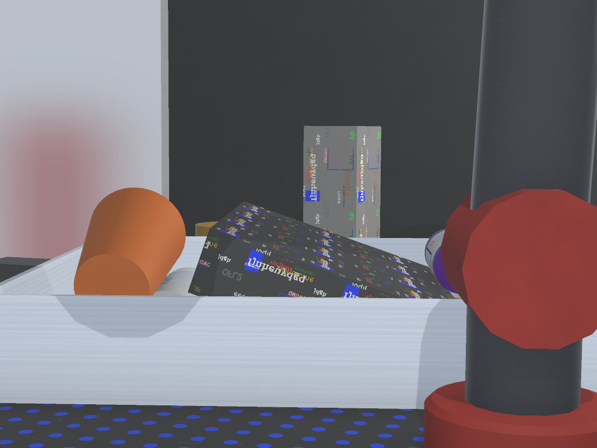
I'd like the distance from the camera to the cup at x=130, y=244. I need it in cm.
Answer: About 74 cm
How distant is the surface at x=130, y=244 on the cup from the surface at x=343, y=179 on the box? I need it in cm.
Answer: About 49 cm
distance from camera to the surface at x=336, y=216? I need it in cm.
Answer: About 120 cm
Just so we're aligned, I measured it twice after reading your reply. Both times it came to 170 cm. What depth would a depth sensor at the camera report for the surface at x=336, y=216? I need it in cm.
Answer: 170 cm
